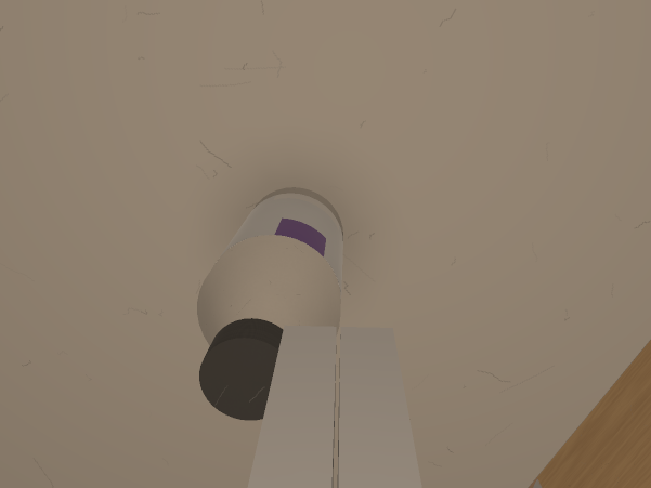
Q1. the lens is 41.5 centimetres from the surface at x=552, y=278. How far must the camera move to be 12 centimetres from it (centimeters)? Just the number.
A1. 29.5

